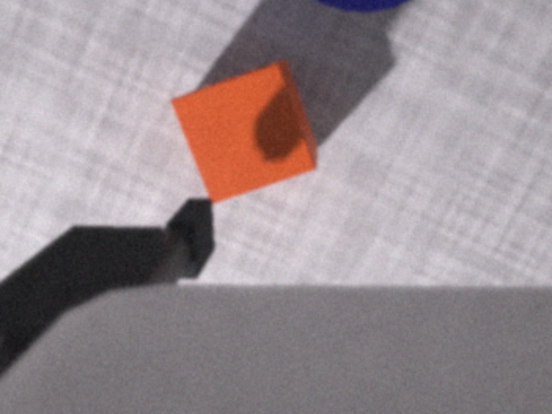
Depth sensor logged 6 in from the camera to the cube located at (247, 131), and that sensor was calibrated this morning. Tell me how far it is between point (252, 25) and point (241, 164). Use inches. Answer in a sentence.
Going straight from point (252, 25) to point (241, 164) covers 2 in.
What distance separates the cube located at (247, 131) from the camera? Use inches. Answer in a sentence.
Measured from the camera, the cube located at (247, 131) is 6 in away.
